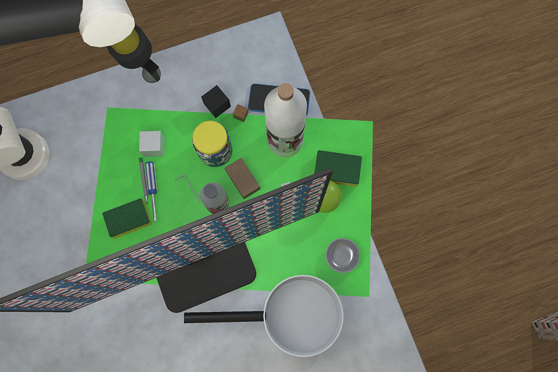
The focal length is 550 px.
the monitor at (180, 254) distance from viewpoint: 102 centimetres
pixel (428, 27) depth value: 233 centimetres
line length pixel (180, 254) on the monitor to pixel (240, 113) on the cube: 45 centimetres
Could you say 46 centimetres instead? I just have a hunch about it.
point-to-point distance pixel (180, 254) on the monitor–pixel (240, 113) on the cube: 45 centimetres
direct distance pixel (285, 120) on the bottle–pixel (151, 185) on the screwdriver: 40 centimetres
